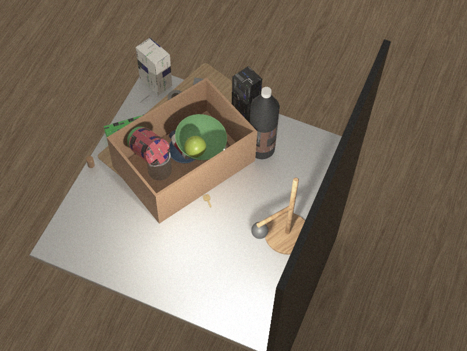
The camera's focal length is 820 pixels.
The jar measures 0.08 m across.
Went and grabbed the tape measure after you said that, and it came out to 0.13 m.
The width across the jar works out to 0.13 m.
